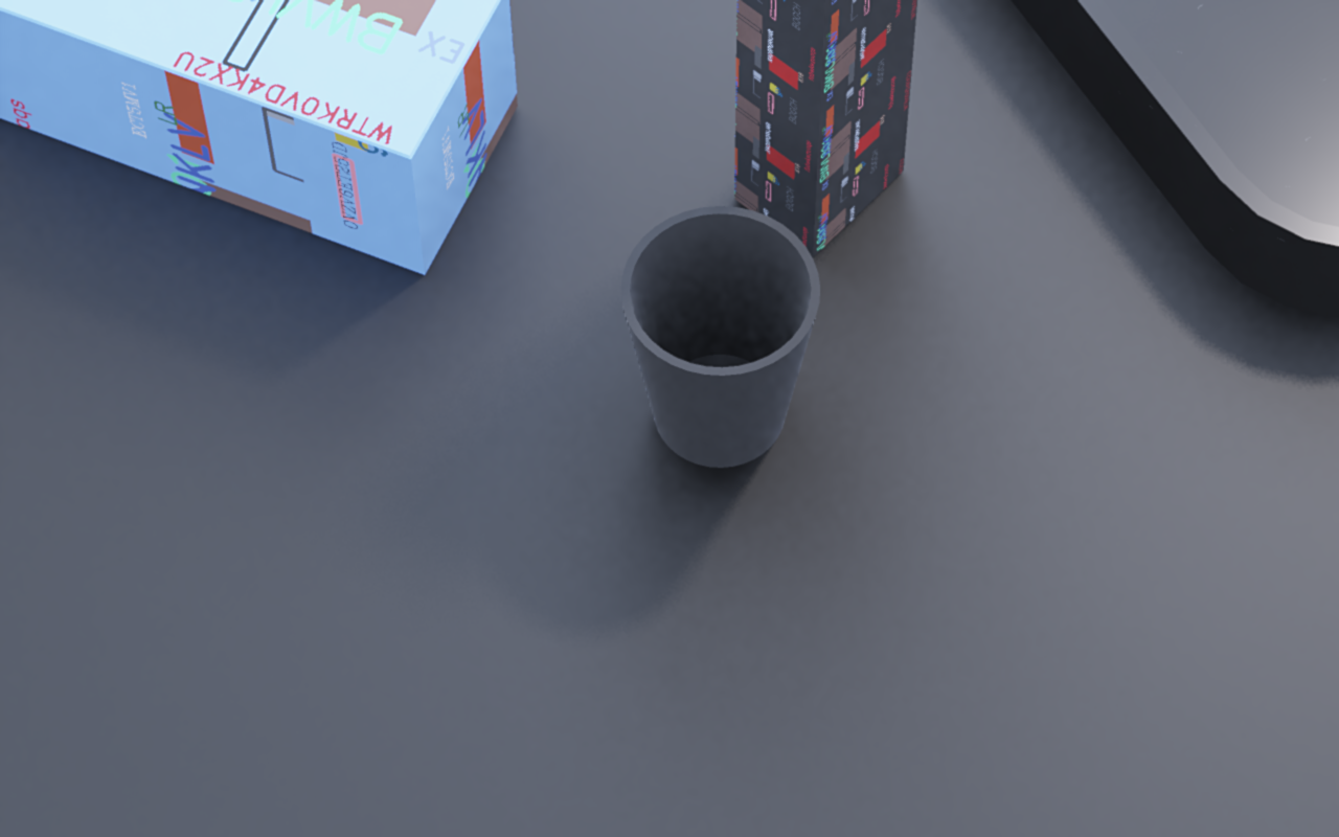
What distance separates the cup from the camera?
1.29 meters.
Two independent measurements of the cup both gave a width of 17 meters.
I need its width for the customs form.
I think there's been a mix-up: it looks like 0.06 meters, not 17 meters.
